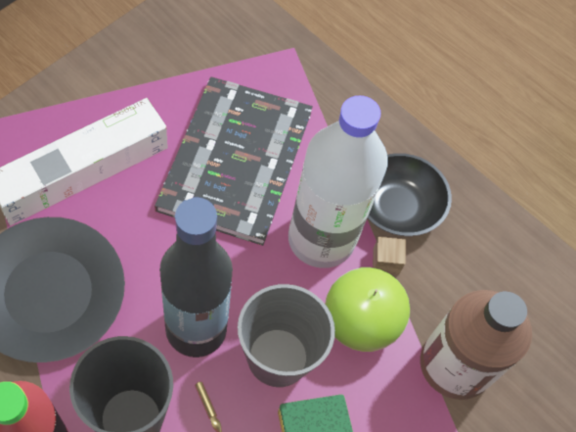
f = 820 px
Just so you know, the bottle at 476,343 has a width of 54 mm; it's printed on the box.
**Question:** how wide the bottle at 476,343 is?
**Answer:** 54 mm.

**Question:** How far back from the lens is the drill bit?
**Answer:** 616 mm.

